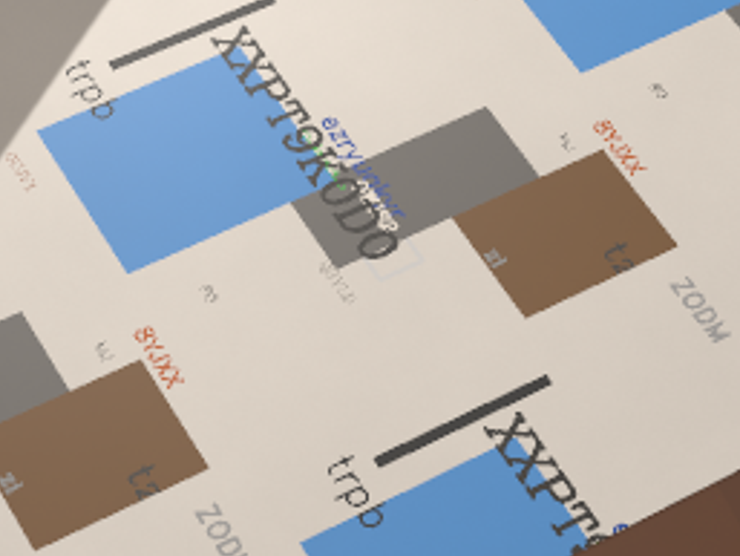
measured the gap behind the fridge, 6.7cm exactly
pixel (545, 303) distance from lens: 54cm
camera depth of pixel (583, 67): 58cm
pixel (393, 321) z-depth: 54cm
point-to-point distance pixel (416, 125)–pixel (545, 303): 5cm
